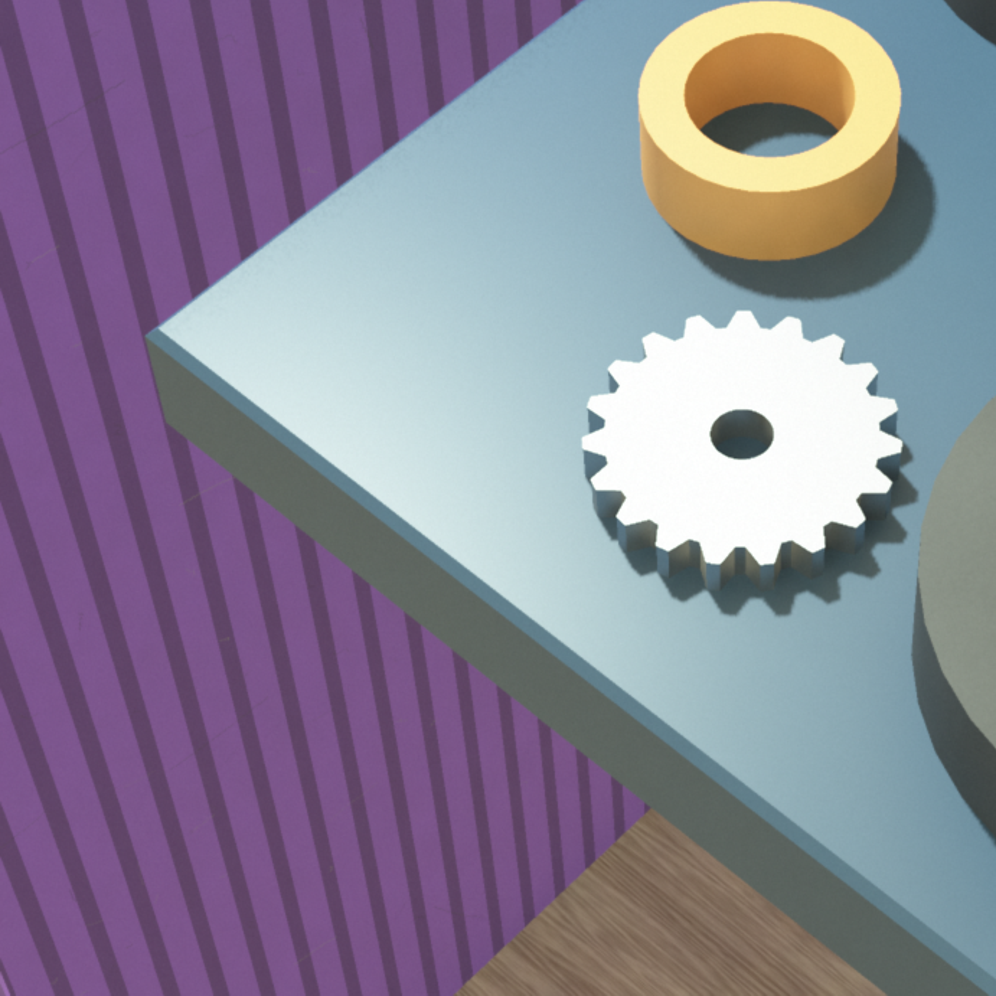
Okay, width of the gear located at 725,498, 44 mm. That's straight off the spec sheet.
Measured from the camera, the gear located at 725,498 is 417 mm away.
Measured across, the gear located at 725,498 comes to 44 mm.
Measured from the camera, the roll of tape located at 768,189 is 439 mm away.
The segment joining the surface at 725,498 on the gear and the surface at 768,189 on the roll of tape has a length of 50 mm.
